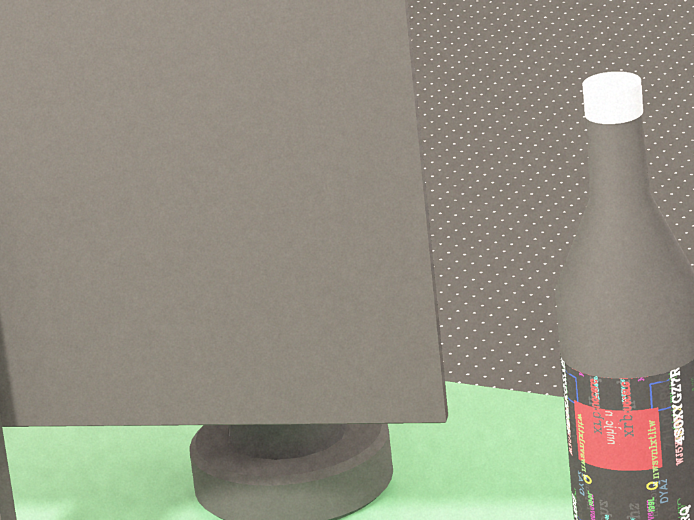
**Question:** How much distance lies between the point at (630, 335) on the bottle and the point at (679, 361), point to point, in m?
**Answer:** 0.03

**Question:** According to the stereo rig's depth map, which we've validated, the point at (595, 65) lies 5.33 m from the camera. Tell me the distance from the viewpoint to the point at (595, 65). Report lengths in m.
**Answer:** 5.33

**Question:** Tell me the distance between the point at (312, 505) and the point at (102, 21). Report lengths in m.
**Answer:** 0.37

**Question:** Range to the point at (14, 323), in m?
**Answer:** 1.82

